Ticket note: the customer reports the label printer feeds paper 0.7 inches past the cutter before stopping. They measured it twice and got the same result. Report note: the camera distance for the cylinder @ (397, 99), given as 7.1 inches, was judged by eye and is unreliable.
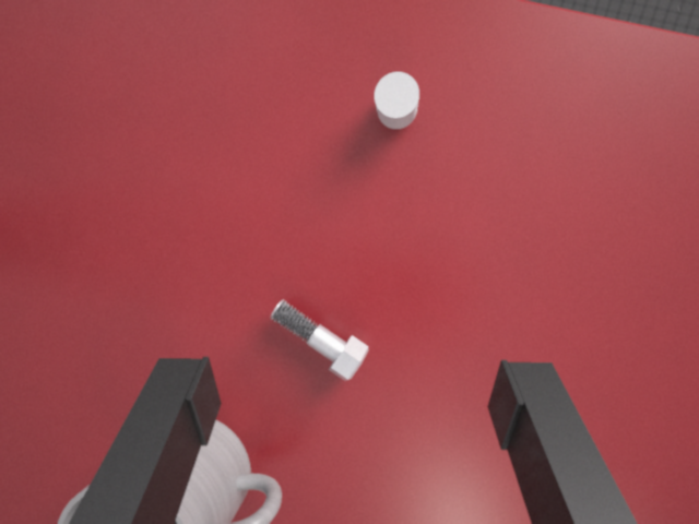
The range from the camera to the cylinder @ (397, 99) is 9.3 inches.
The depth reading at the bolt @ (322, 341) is 10.5 inches.
